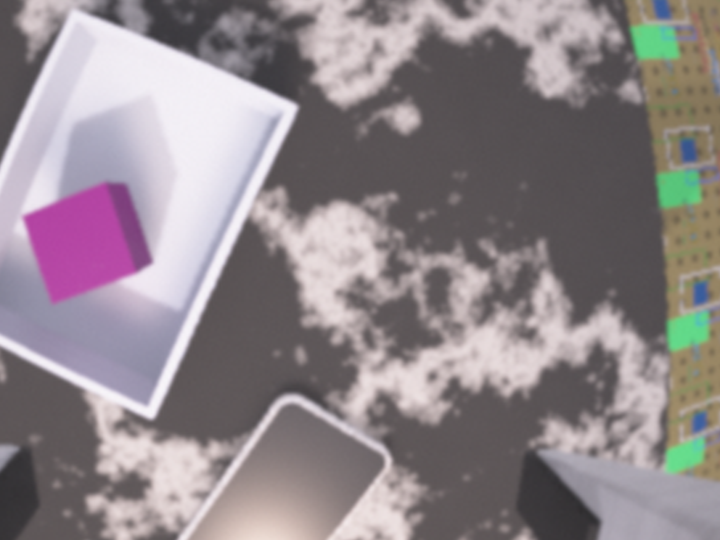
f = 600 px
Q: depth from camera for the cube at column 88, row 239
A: Looks like 243 millimeters.
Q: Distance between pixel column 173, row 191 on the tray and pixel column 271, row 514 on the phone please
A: About 184 millimeters.
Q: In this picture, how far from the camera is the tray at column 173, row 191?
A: I'd estimate 288 millimeters.
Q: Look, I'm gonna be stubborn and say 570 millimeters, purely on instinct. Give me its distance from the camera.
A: About 288 millimeters.
